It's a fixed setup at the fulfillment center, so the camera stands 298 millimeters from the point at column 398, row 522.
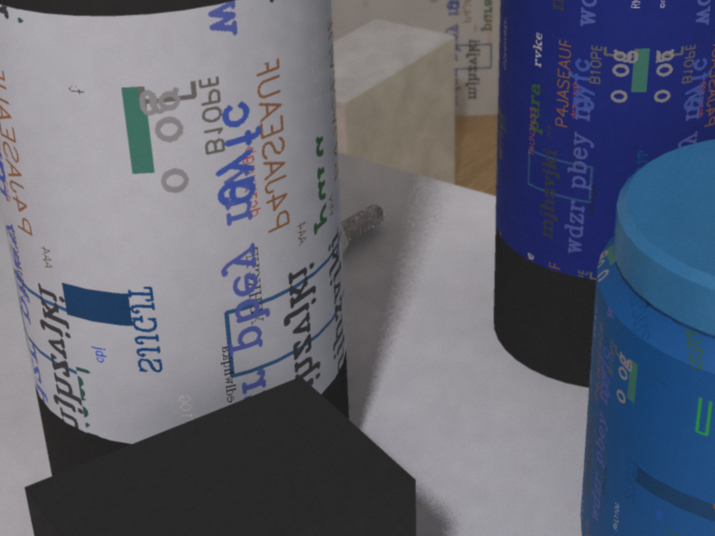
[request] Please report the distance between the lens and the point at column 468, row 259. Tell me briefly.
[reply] The point at column 468, row 259 sits 499 millimeters from the camera.
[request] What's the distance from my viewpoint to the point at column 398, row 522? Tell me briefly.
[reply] In camera coordinates, the point at column 398, row 522 has a depth of 298 millimeters.
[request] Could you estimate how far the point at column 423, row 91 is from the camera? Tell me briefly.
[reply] The z-distance from the camera to the point at column 423, row 91 is 2324 millimeters.
